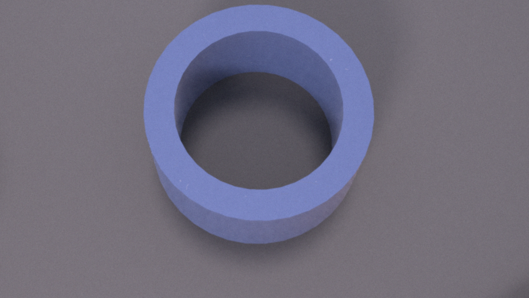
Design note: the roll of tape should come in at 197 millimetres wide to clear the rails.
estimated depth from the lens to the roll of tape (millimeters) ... 414
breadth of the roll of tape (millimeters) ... 102
